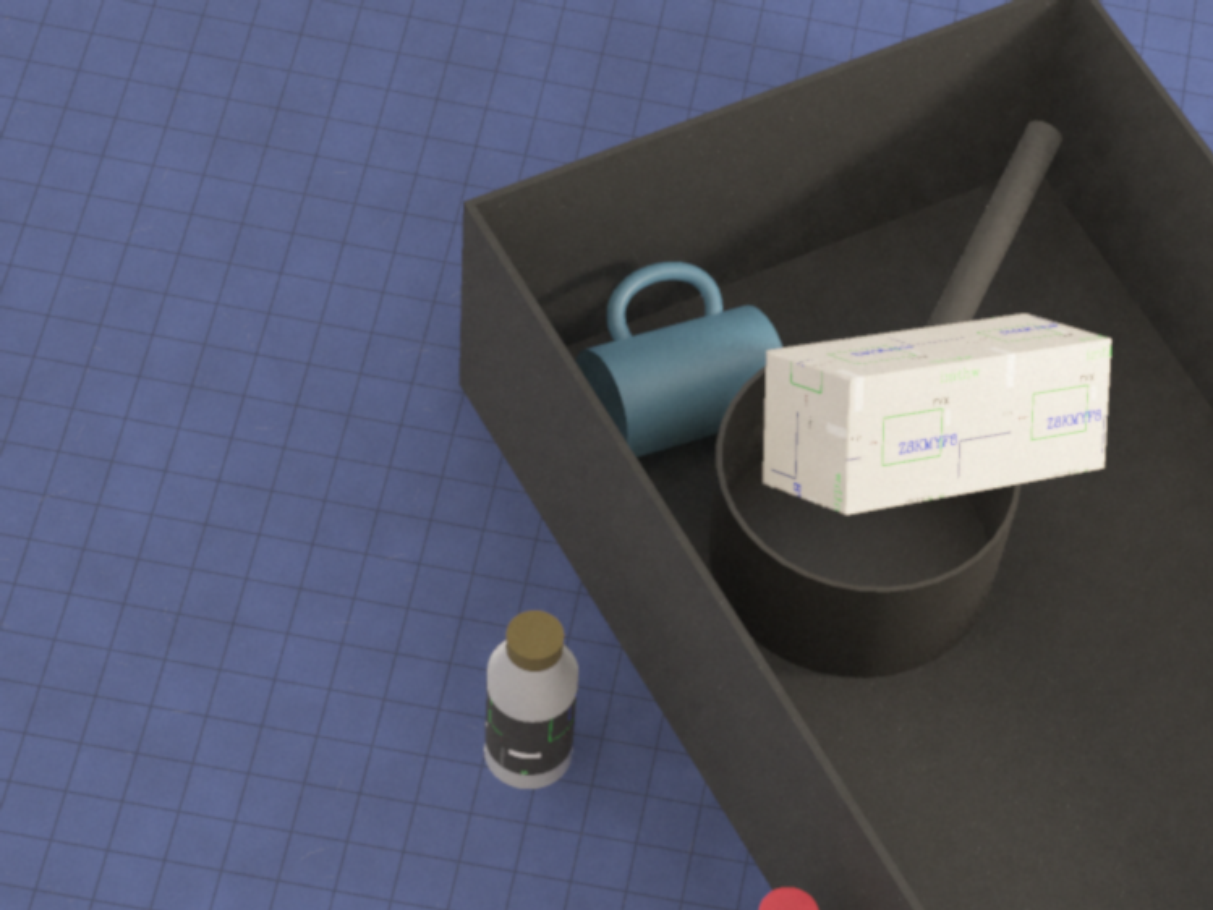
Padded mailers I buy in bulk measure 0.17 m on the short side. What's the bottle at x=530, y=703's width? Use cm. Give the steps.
Depth ≈ 192.3 cm
Endpoints: (486, 697), (575, 701)
Span in the image = √((575 - 486)² + (701 - 697)²) = 89 px
Focal length ≈ 3640 px
Actual span = depth × span in the image / focal length = 192.3 × 89 / 3640 = 4.7 cm
